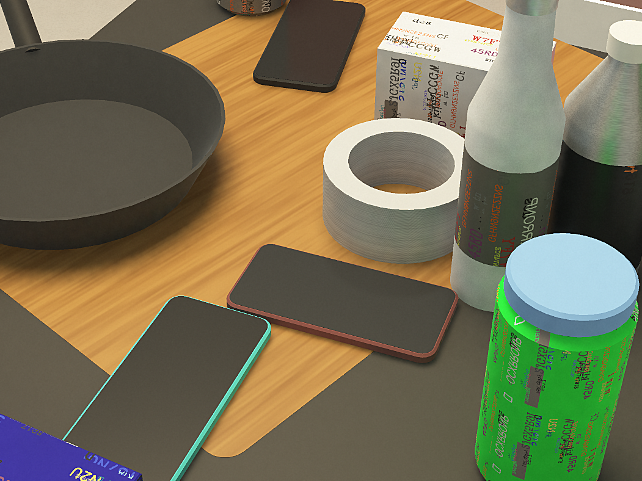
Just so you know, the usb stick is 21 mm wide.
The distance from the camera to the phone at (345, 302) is 782 mm.
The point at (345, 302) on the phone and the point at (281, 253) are 67 mm apart.
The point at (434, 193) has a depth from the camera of 809 mm.
